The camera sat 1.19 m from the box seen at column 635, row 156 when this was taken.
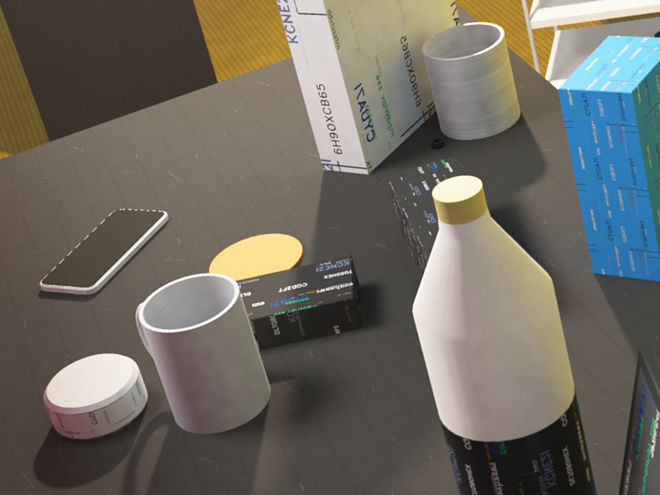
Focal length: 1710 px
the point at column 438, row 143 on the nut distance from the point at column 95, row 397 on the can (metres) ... 0.43
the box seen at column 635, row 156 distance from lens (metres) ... 1.19
